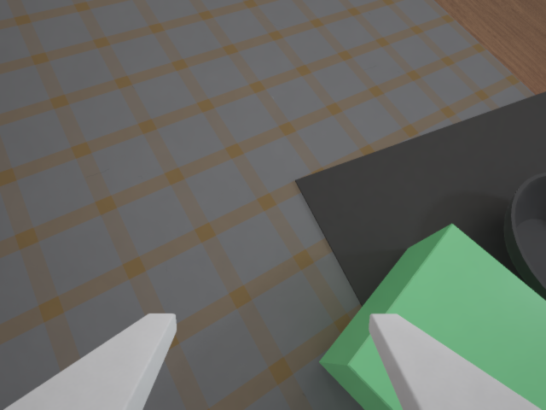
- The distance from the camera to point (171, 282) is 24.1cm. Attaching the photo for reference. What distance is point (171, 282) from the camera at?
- 24.1cm
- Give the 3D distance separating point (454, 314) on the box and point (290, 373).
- 11.5cm
